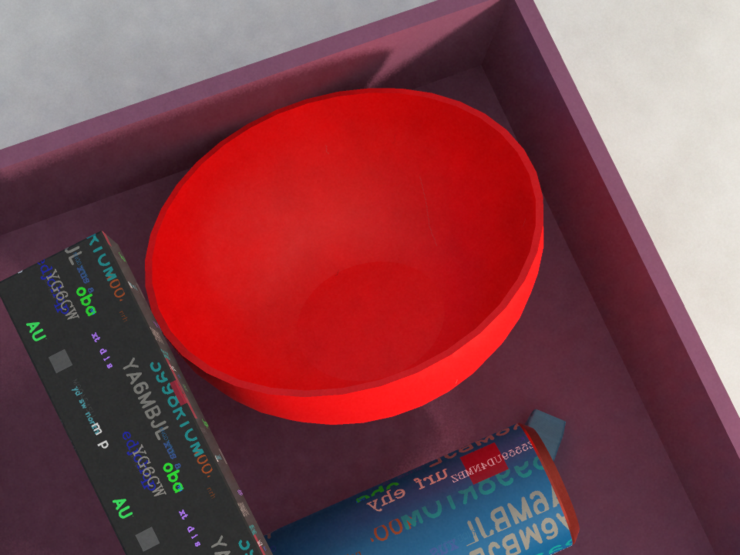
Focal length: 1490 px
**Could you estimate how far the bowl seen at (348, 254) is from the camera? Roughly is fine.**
66cm

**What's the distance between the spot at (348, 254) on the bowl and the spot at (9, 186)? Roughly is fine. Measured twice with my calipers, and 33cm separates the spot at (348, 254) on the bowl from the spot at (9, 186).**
33cm

